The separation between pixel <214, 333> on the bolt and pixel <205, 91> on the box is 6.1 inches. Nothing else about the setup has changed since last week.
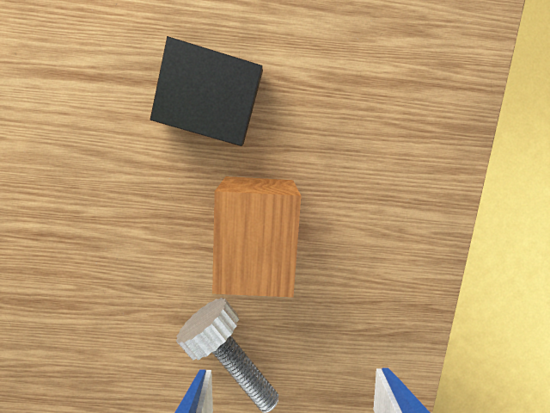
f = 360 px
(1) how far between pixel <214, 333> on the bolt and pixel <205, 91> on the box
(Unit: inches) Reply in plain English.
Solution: 6.1 inches, going by the figure you gave.
